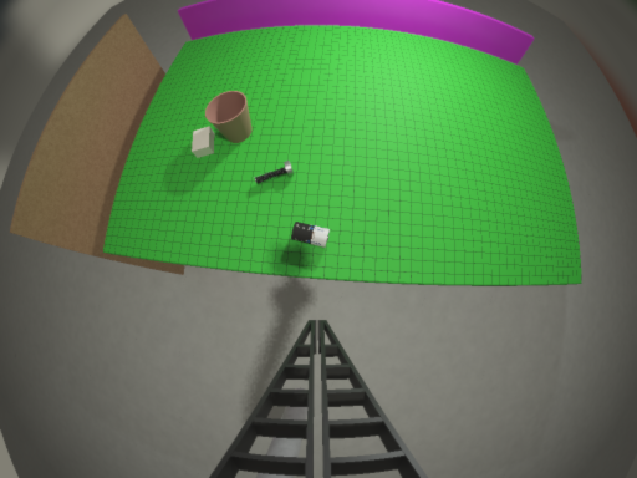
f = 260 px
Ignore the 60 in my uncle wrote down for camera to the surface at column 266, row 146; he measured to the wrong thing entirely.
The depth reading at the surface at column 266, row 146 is 20.1 in.
